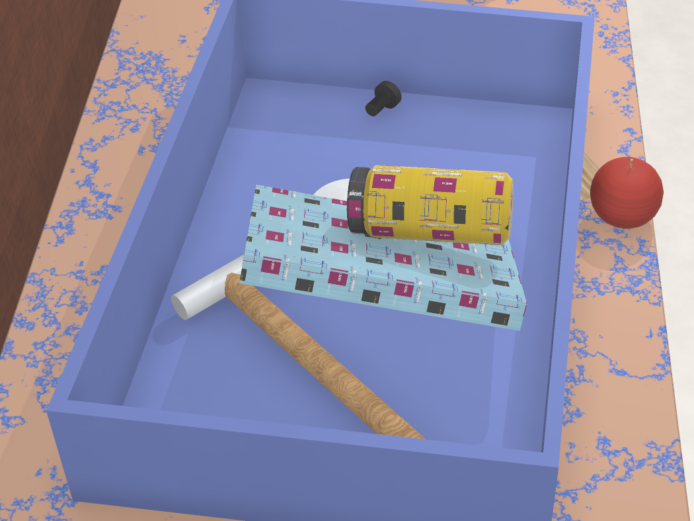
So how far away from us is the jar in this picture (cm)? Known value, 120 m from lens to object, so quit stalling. That 120 m doesn't fit this picture. I'd estimate 120.7 centimetres.
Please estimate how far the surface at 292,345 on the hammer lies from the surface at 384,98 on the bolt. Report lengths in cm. 37.6 centimetres.
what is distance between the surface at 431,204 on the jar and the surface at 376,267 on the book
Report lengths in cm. 7.5 centimetres.
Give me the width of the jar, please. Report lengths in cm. 6.5 centimetres.
